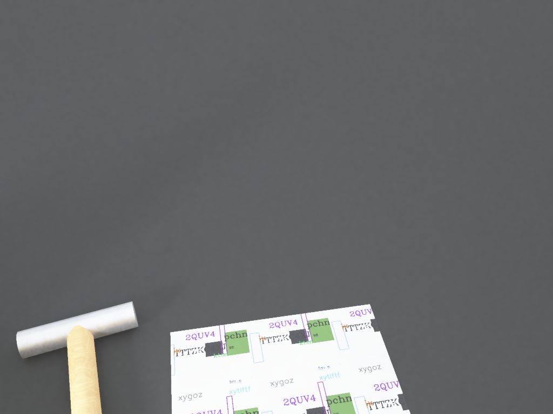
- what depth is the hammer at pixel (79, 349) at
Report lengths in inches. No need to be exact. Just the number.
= 20
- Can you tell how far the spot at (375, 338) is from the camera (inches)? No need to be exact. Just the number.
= 21
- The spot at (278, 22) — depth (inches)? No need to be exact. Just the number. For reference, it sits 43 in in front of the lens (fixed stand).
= 43
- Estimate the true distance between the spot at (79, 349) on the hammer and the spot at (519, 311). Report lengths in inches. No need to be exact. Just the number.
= 17
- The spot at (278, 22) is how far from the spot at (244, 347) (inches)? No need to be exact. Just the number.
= 31
